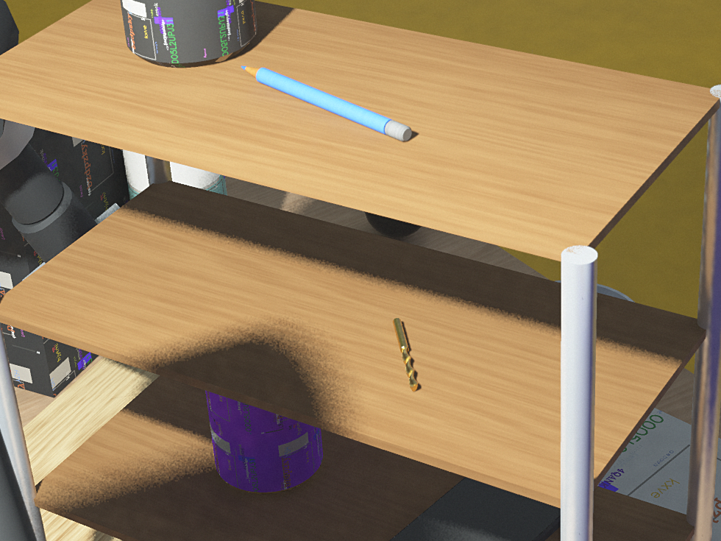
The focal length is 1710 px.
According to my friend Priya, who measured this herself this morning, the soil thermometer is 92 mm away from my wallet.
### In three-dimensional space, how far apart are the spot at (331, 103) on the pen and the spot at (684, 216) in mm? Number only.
2314

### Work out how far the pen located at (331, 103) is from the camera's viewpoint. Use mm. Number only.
937

